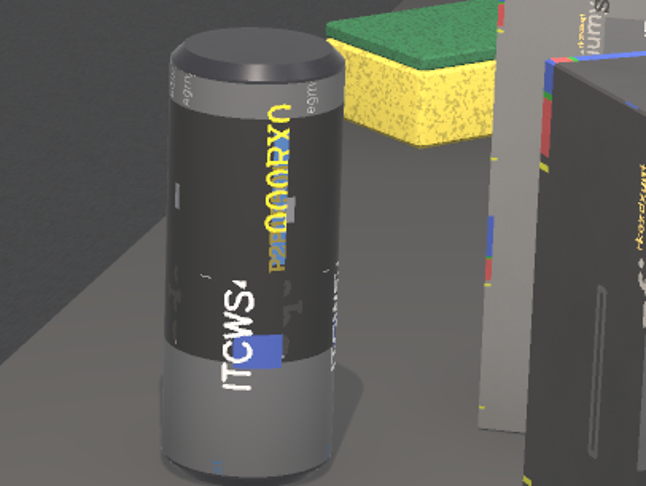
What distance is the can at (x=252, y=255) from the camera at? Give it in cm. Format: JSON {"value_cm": 115.9}
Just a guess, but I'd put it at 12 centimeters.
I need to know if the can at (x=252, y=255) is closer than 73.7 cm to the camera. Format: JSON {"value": false}
